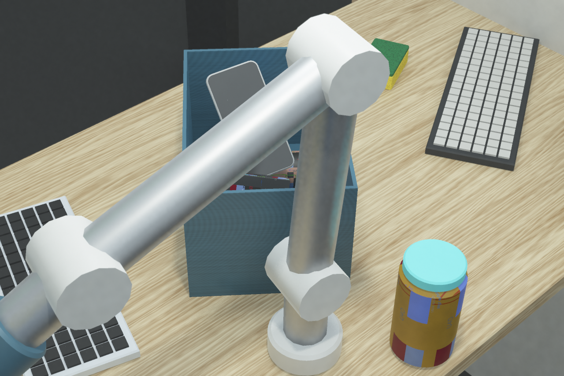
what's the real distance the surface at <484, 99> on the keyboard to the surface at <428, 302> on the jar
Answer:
21.7in
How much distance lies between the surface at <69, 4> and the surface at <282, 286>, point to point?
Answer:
106.6in
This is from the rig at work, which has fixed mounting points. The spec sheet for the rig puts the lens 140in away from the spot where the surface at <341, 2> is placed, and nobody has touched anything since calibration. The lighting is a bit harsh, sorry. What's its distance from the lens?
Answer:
140in
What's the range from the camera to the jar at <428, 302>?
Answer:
40in
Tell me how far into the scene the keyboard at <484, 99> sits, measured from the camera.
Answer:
58.3in
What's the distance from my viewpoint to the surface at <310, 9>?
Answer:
138.3in
